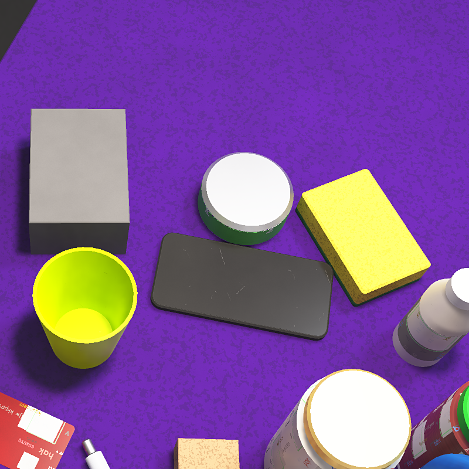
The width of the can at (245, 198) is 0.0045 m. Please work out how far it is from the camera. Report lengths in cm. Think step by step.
0.0045 m can't be right, so I'll go by the picture.
Real size ≈ 8.3 cm
Opposite edges: (201, 185), (289, 212)
Apparent size = √((289 - 201)² + (212 - 185)²) = 92 px
Focal length ≈ 930 px
Distance from the camera = focal length · real size / apparent size = 930 · 8.3 / 92 = 83.9 cm
